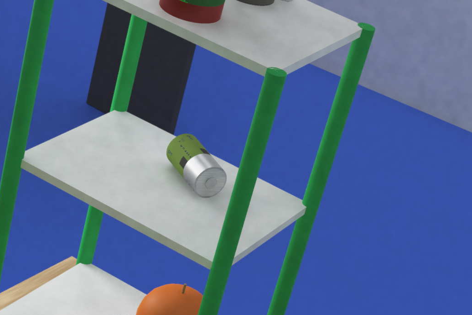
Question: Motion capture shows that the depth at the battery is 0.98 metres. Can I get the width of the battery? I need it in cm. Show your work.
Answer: Depth = 98.0 cm (from the question)
Endpoints: (183, 177), (210, 153)
Span in the image = sqrt((210 - 183)**2 + (177 - 153)**2) = 36 px
Focal length ~ 1370 px
True span = depth * span in the image / focal length = 98.0 * 36 / 1370 = 2.6 cm
